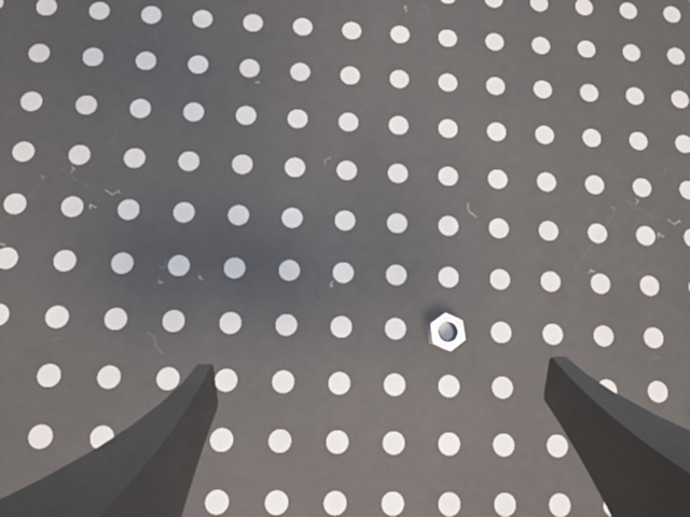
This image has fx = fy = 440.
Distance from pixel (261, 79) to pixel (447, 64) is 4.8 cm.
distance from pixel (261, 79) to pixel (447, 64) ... 4.8 cm
